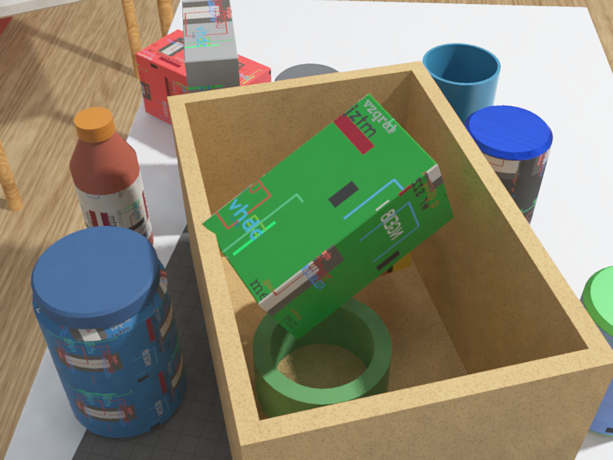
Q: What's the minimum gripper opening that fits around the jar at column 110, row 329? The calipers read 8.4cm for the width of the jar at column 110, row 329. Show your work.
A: Actual size = 8.4 cm, as given
So the width is 8.4 cm.
